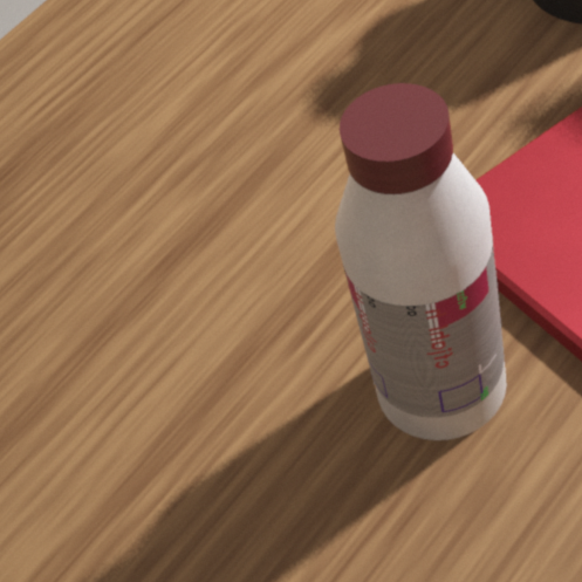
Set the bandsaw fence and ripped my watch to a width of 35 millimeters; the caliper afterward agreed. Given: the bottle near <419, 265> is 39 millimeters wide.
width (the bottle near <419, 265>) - 39 millimeters.
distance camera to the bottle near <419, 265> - 289 millimeters.
